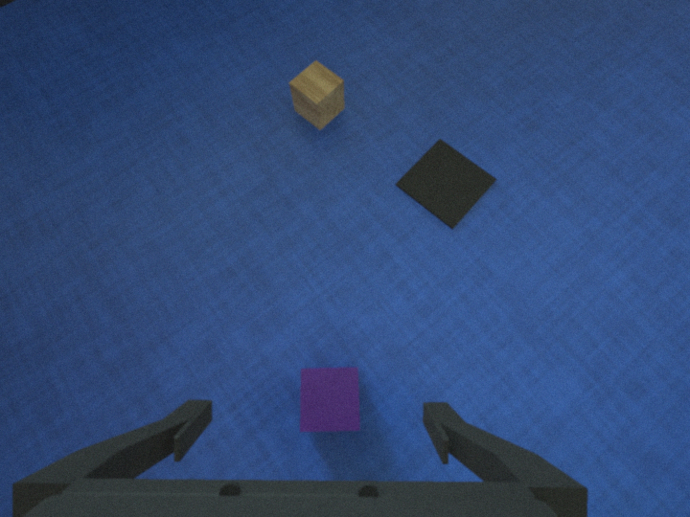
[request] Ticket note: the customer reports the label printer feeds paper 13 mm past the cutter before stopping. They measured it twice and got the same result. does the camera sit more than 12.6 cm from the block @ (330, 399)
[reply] yes
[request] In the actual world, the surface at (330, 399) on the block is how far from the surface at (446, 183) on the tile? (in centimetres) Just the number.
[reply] 16.4
